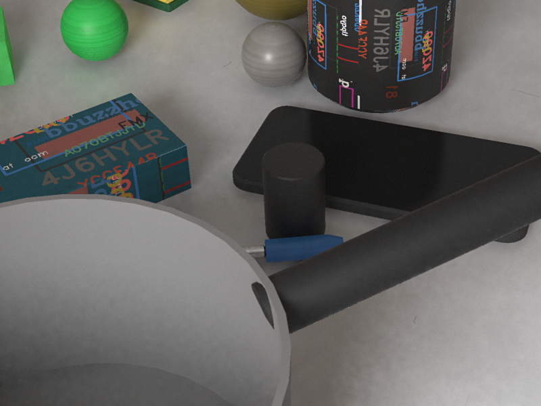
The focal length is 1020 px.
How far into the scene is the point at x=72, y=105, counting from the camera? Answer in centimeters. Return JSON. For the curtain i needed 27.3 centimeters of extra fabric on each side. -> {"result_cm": 61.9}
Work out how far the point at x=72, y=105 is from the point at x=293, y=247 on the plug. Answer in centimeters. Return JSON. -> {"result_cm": 19.7}
